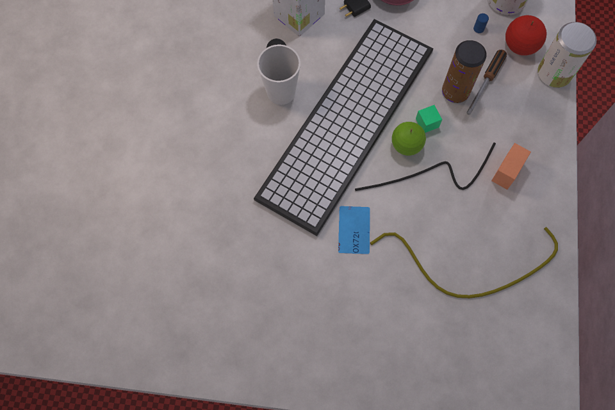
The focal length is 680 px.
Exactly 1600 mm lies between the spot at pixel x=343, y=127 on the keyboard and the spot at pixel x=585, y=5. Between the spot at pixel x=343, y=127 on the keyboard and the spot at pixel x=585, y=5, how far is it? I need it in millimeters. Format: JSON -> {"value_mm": 1600}
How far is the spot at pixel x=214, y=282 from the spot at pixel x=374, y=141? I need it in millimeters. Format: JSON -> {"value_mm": 375}
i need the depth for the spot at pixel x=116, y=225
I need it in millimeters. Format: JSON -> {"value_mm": 1177}
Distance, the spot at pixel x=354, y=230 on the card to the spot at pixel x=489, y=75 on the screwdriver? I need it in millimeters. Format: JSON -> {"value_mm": 390}
